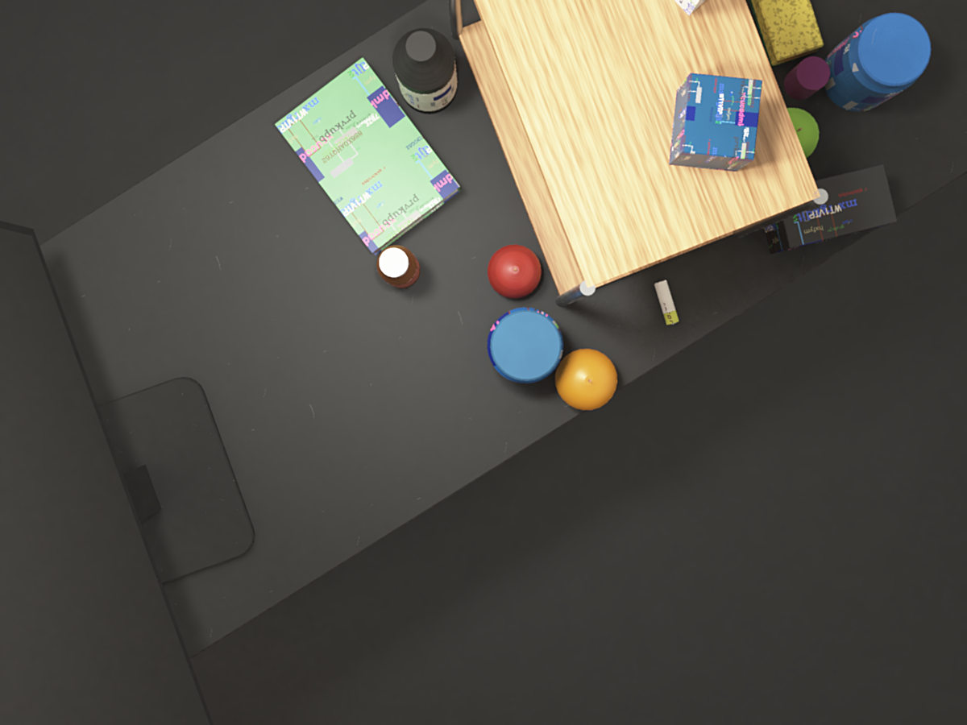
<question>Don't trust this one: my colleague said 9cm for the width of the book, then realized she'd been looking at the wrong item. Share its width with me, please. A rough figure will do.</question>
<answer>12cm</answer>
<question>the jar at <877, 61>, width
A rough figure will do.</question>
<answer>8cm</answer>
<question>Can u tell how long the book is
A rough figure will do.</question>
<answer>18cm</answer>
